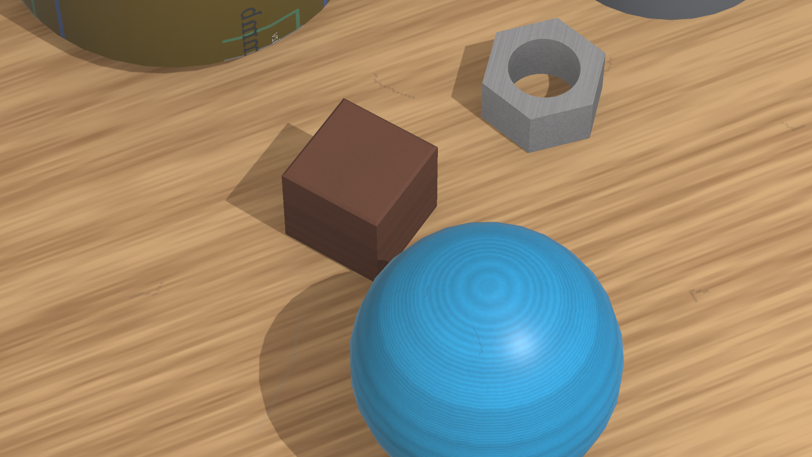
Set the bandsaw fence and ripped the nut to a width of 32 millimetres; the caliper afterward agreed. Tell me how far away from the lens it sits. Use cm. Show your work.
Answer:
Physical size ≈ 3.2 cm (given)
Edge pixels: (485, 71), (599, 99)
Size in pixels = √((599 - 485)² + (99 - 71)²) = 117 px
Focal length ≈ 2810 px
Depth = focal length · physical size / size in pixels = 2810 · 3.2 / 117 = 76.9 cm
